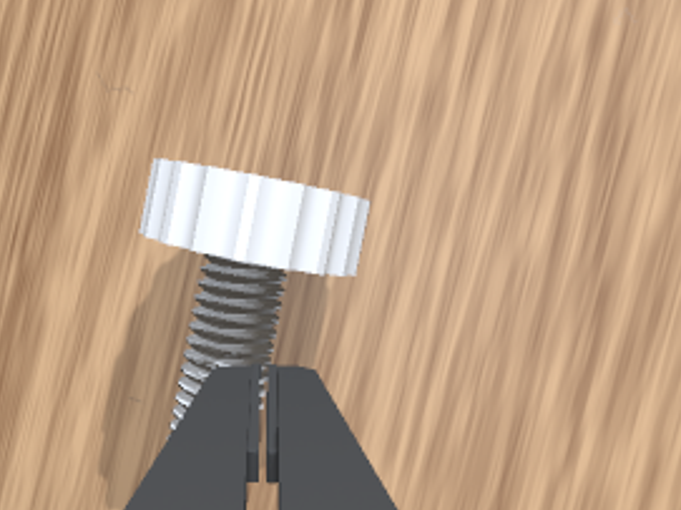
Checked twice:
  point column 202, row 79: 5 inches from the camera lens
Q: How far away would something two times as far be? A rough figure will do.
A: 10 inches
